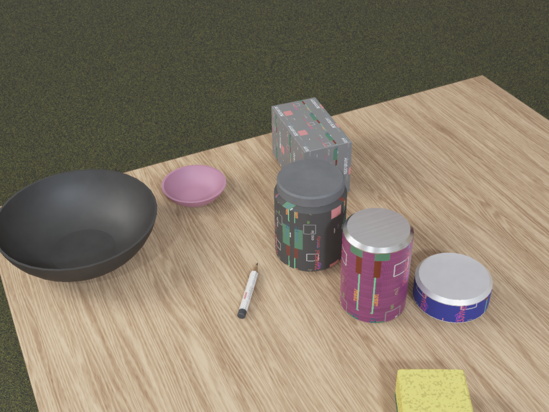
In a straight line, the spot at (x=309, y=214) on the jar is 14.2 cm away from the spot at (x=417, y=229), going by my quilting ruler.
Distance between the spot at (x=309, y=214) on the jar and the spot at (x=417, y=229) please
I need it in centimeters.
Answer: 14.2 cm.
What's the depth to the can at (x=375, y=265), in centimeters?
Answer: ~60.1 cm.
